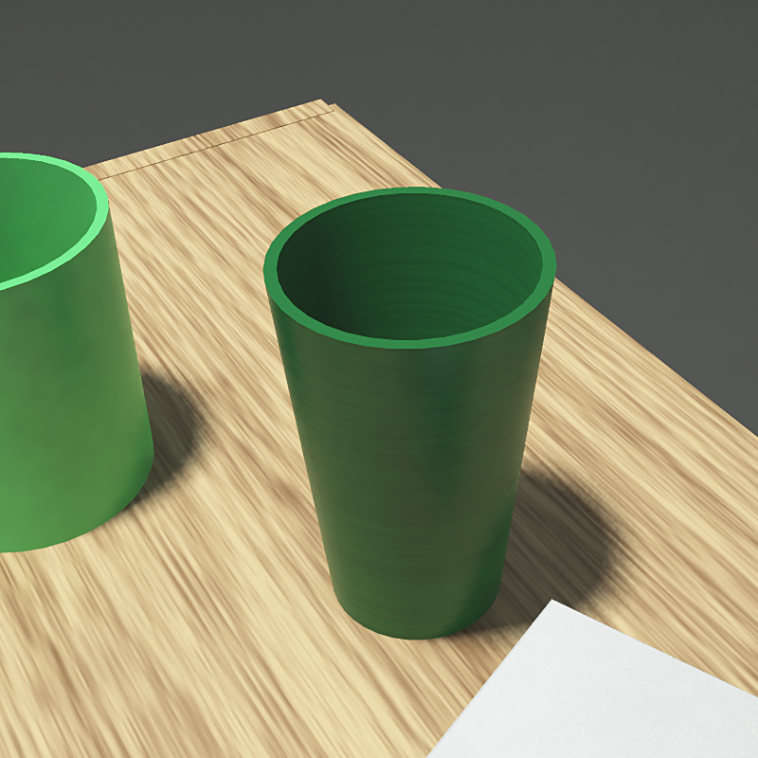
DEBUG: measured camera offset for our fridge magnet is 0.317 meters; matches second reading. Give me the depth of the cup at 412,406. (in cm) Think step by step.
True size ≈ 5.6 cm
Endpoints: (289, 389), (527, 432)
Size in pixels = sqrt((527 - 289)^2 + (432 - 389)^2) = 242 px
Focal length ≈ 1320 px
Distance = focal length * true size / size in pixels = 1320 * 5.6 / 242 = 30.5 cm
